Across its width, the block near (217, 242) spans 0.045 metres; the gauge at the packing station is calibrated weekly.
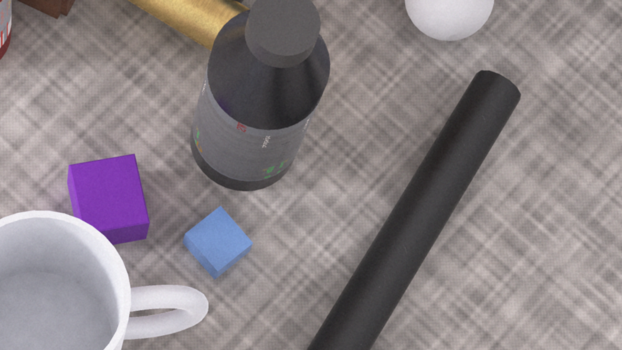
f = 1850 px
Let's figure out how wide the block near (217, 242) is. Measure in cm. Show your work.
Actual span = 4.5 cm (your figure)
There's nothing to calculate: the width is 4.5 cm.
